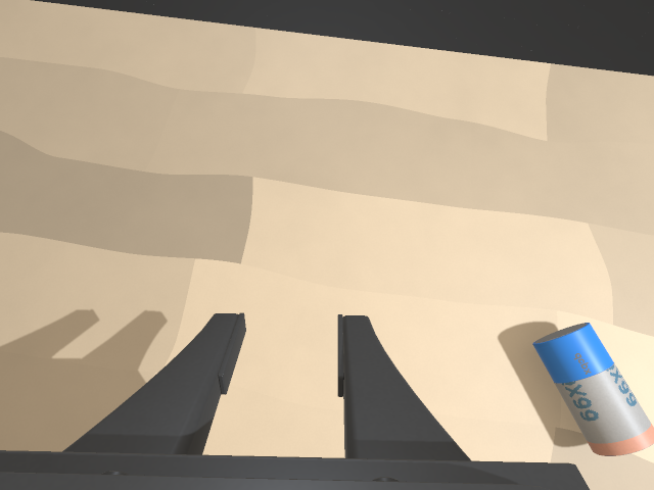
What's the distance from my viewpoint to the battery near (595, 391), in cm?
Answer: 16.3 centimeters.
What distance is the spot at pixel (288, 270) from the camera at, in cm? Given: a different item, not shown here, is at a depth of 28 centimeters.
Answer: 20.5 centimeters.
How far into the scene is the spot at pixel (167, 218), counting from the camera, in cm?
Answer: 21.4 centimeters.
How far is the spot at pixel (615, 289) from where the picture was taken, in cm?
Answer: 20.1 centimeters.
